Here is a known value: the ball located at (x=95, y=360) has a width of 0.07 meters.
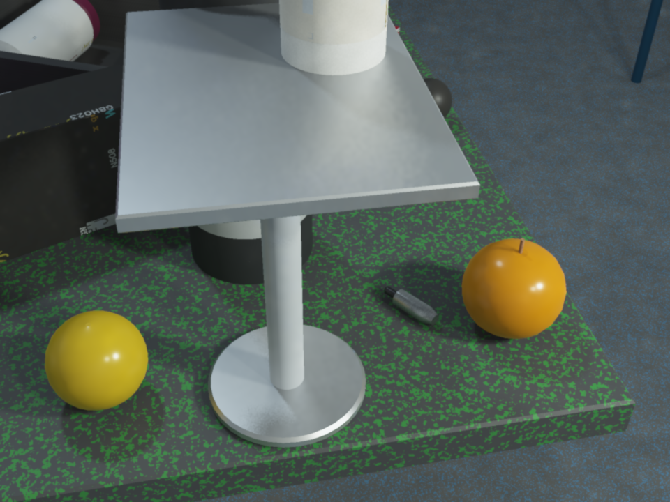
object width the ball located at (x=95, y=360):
0.07 meters
